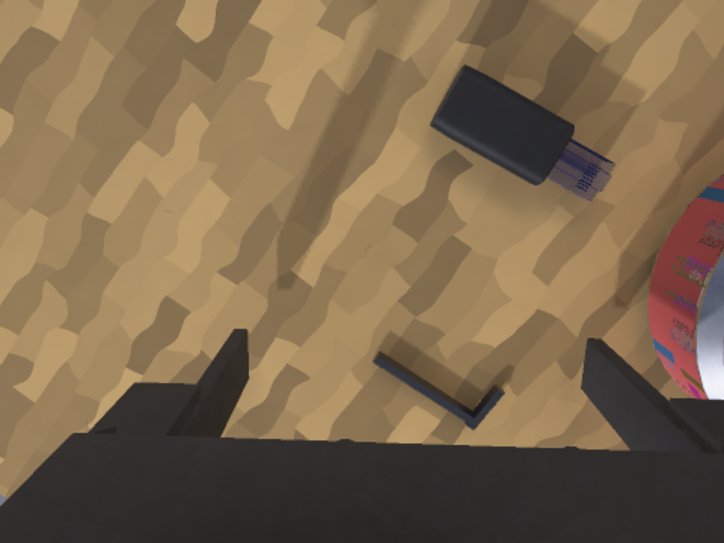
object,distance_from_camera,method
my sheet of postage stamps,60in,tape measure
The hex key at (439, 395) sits 7in from the camera.
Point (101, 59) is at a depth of 6.3in.
